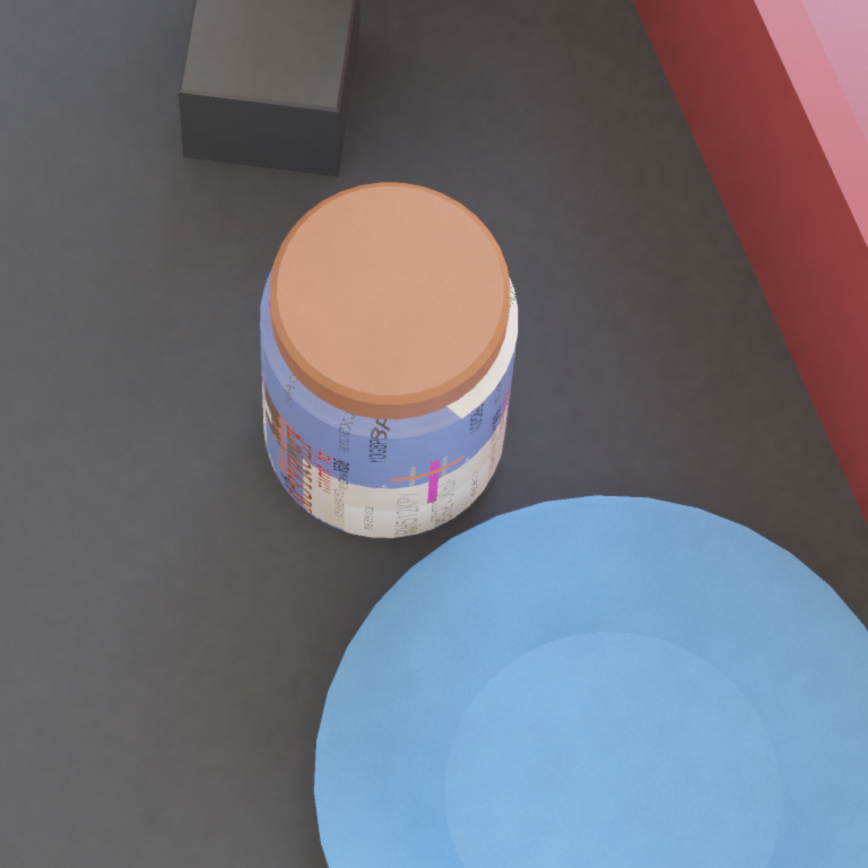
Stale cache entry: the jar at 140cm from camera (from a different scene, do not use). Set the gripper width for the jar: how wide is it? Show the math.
Distance from the camera ≈ 109.4 cm
Opposite edges: (261, 359), (513, 359)
Apparent size = 513 - 261 = 252 px
Focal length ≈ 4030 px
Actual size = distance from the camera * apparent size / focal length = 109.4 * 252 / 4030 = 6.8 cm
